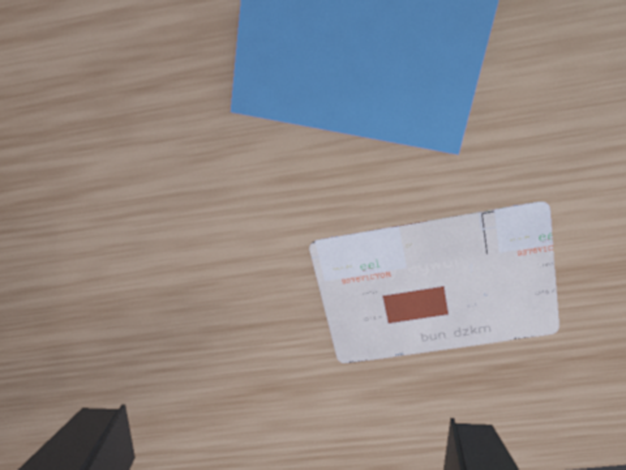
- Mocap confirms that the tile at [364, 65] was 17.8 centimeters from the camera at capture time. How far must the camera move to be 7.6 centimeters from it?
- 10.2 centimeters
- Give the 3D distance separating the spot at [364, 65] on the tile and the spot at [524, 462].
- 17.7 centimeters
